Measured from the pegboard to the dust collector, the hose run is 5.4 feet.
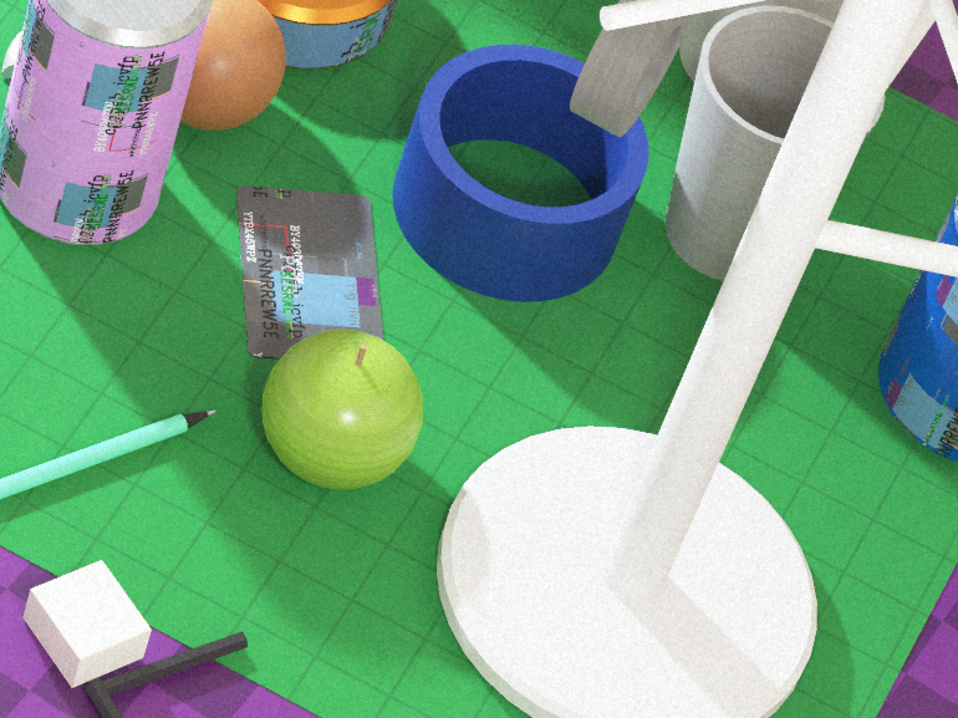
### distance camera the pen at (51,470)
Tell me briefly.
The z-distance from the camera to the pen at (51,470) is 5.5 feet.

